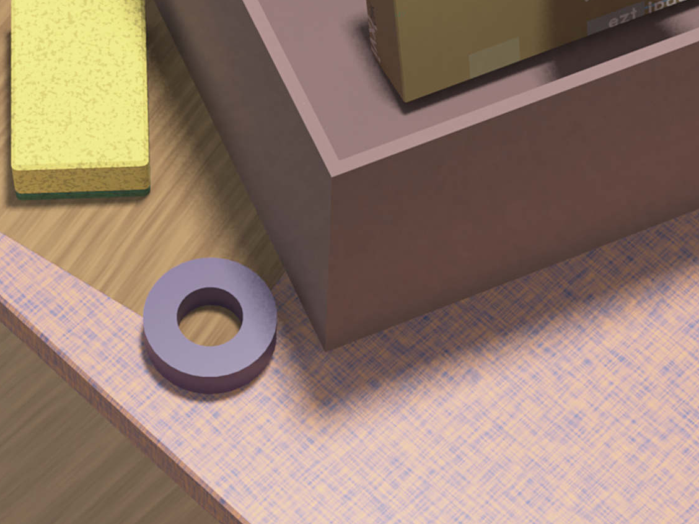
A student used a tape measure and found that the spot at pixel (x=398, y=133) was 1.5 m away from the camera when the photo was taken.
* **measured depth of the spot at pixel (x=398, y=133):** 1.5 m
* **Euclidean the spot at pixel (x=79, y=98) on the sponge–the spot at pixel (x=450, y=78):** 0.19 m
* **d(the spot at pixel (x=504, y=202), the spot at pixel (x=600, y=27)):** 0.17 m
